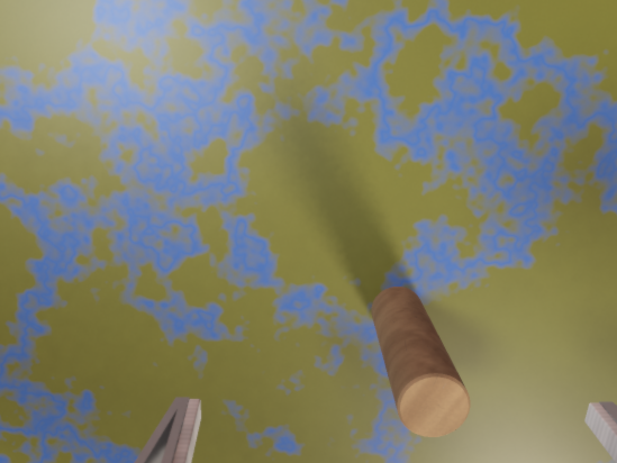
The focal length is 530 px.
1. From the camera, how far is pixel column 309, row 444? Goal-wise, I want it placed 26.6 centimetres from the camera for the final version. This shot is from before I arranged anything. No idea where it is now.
roughly 23.2 centimetres
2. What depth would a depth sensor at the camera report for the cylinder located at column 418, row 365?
roughly 15.3 centimetres
